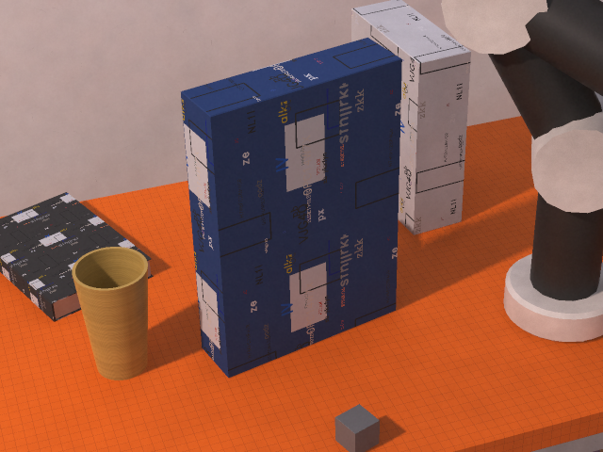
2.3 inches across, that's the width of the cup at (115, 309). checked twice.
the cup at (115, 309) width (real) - 2.3 inches.
